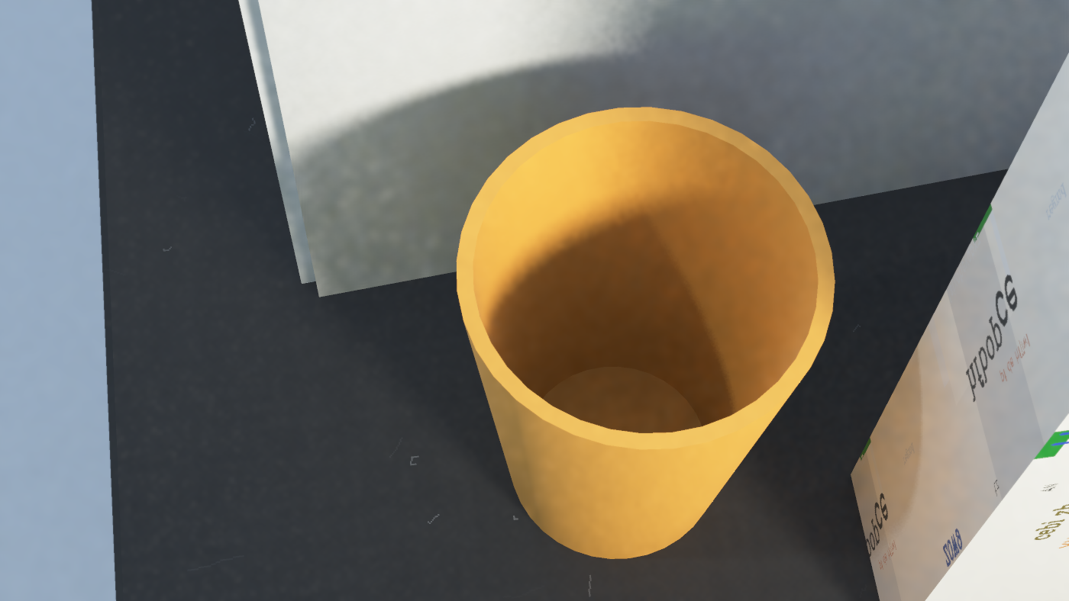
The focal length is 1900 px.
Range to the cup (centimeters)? 41.8 cm.
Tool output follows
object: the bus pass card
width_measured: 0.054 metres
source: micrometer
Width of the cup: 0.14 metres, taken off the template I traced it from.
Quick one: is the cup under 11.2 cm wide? No.
